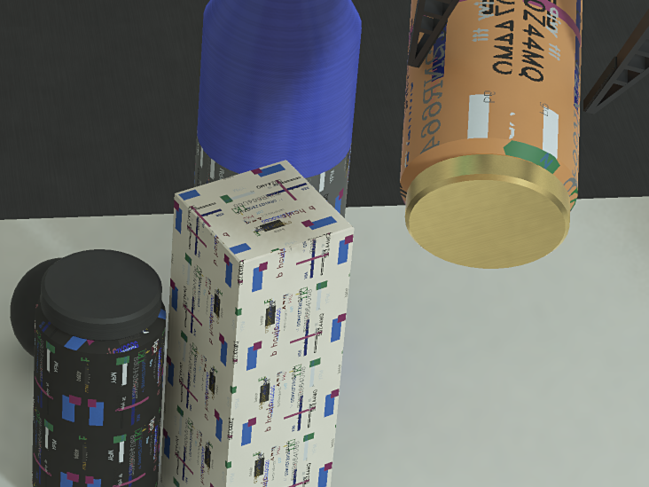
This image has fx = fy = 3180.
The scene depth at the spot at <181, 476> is 1.77 m.
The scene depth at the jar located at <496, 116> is 1.47 m.
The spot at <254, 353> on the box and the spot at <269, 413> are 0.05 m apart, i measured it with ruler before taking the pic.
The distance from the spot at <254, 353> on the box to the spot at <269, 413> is 0.05 m.
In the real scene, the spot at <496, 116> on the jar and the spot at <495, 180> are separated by 0.03 m, point to point.
